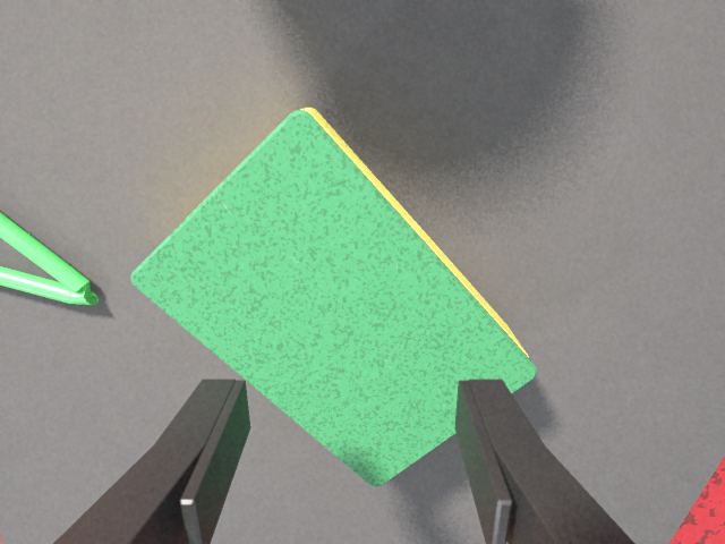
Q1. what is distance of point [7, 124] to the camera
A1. That's 15.3cm.

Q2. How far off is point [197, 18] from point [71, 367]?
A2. Roughly 14.1cm in a straight line.

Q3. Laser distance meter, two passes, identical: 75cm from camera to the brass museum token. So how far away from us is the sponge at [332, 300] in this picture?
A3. Roughly 14.3cm.

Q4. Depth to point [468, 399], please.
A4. The camera is 10.1cm from point [468, 399].

